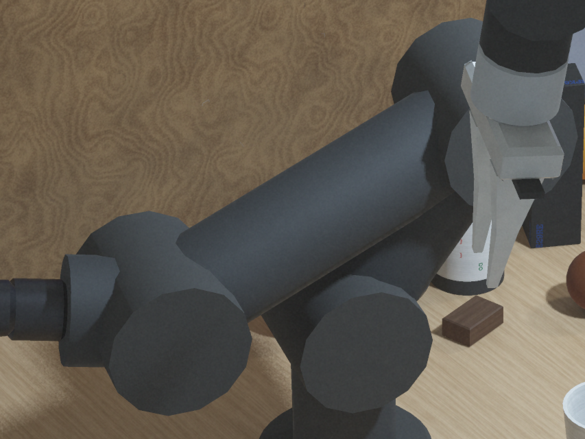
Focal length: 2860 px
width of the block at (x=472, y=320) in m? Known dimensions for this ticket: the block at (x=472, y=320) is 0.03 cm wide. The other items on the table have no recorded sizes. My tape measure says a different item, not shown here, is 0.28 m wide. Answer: It looks closer to 0.03 m, so I'd double-check that 0.03 cm.
